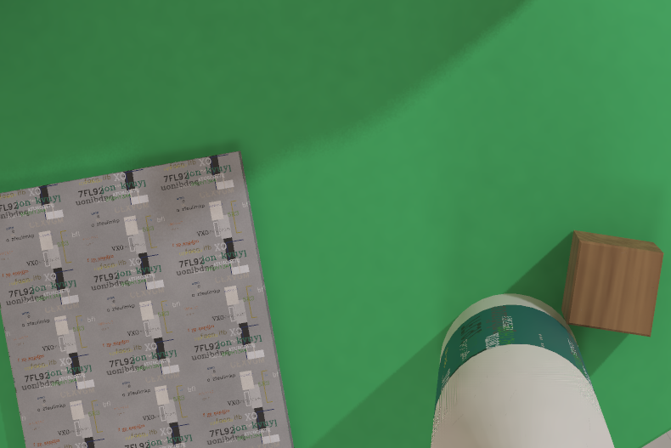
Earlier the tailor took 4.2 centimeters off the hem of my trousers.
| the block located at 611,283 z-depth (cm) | 83.8 |
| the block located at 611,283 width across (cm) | 5.4 |
